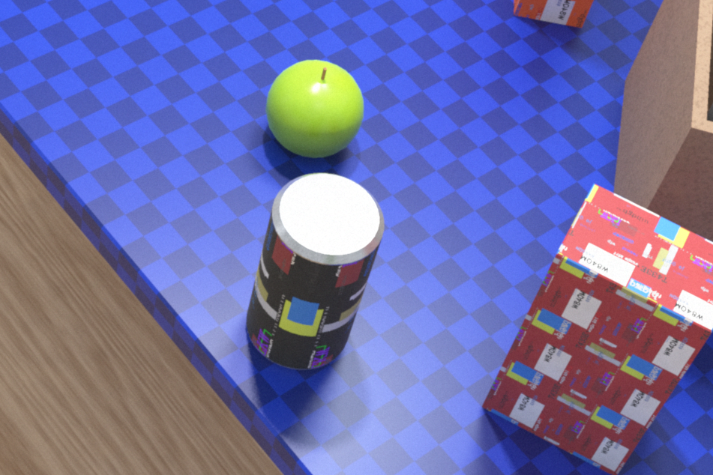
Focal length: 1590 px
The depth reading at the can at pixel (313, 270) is 90.8 cm.
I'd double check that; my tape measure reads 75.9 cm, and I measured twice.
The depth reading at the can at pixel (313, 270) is 75.9 cm.
